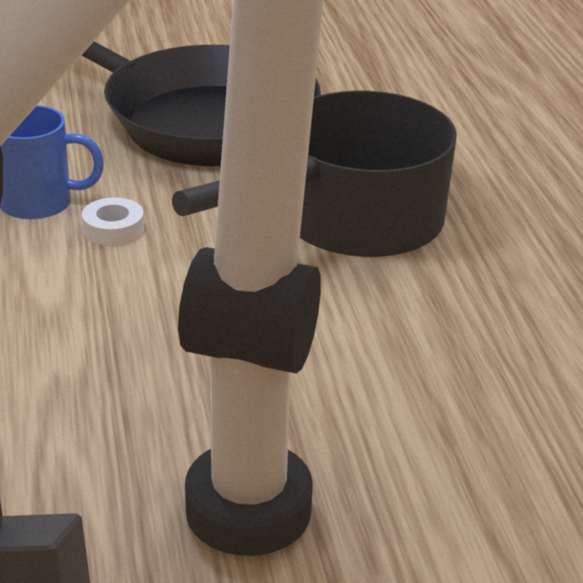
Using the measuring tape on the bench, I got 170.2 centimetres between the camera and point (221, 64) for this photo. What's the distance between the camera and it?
170.2 centimetres

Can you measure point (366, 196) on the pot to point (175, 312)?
23.4 centimetres

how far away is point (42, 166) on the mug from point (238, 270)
56 centimetres

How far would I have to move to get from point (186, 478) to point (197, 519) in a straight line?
3.8 centimetres

